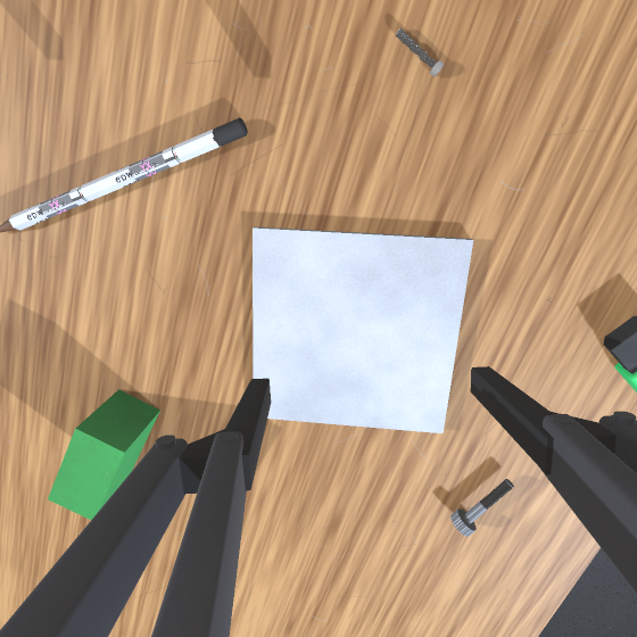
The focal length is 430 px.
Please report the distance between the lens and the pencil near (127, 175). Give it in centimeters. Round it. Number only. 21
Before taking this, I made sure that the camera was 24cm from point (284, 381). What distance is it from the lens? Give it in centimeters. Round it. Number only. 24
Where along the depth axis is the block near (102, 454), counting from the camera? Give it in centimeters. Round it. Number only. 22
